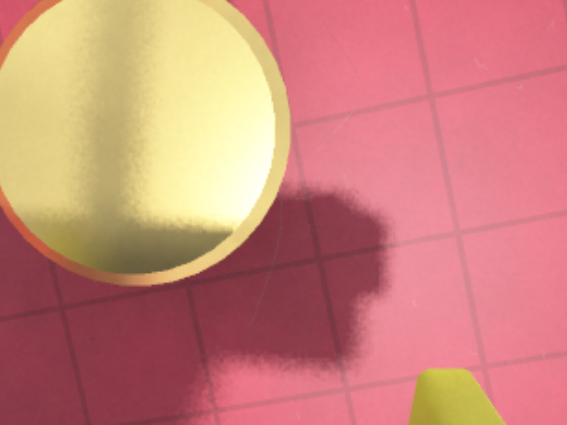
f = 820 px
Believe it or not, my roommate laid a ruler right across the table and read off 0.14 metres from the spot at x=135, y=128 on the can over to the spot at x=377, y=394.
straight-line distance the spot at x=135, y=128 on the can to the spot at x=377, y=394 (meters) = 0.14
